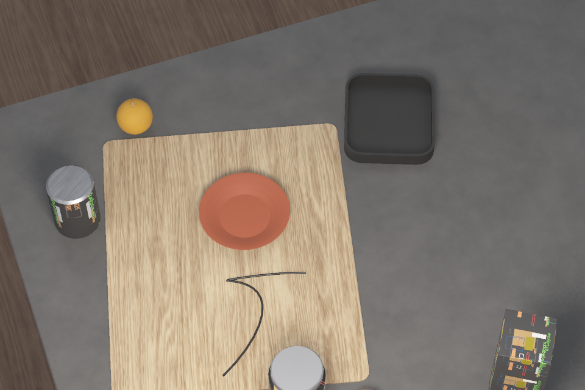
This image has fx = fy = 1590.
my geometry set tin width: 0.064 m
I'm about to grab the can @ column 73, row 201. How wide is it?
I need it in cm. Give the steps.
Depth ≈ 247.2 cm
Opposite edges: (50, 206), (96, 197)
Size in the image = √((96 − 50)² + (206 − 197)²) = 47 px
True size = depth × size in the image ÷ focal length = 247.2 × 47 ÷ 1590 = 7.3 cm
